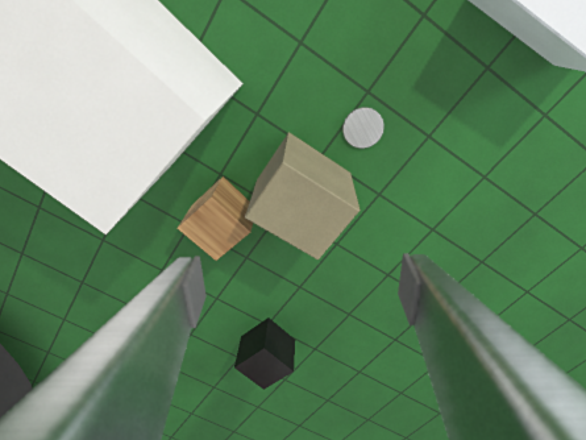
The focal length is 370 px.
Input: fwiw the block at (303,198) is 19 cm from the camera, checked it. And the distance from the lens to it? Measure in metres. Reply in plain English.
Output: The block at (303,198) is at a depth of 0.19 metres.
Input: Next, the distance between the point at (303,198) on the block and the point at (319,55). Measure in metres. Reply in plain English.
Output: Measured point to point, the point at (303,198) on the block and the point at (319,55) are 0.083 metres apart.
